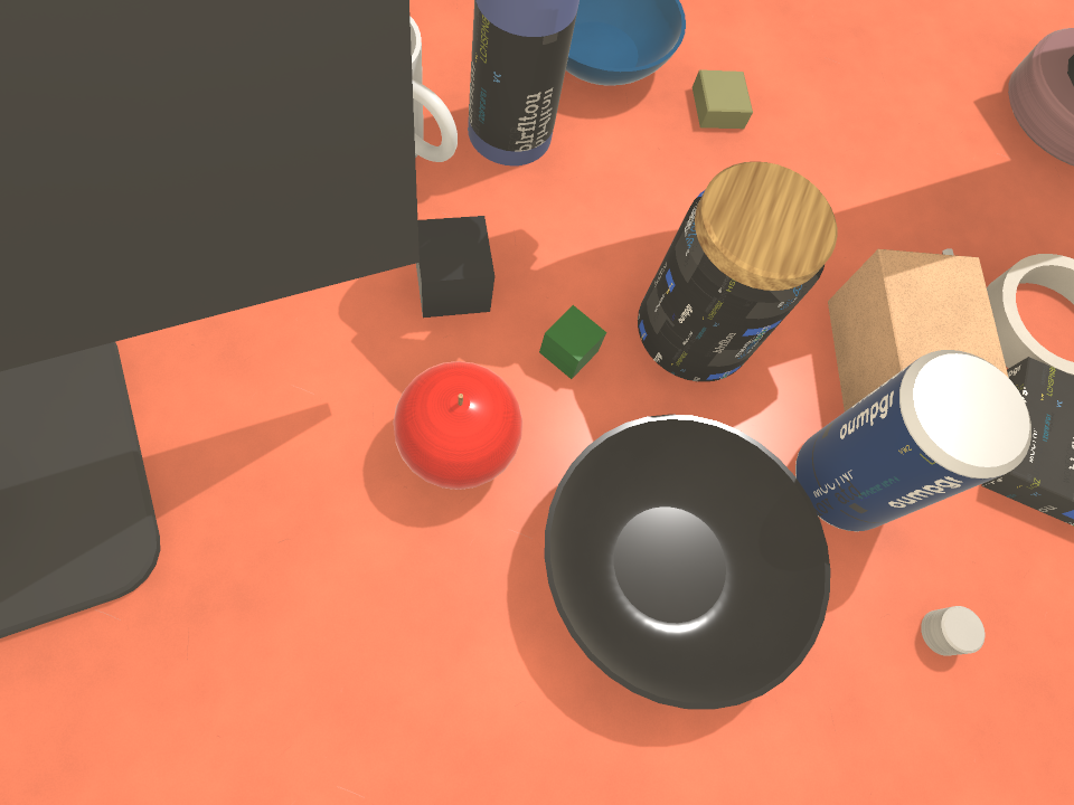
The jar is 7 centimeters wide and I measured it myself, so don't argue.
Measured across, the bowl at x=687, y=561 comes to 14.9 centimeters.
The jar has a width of 7 centimeters.
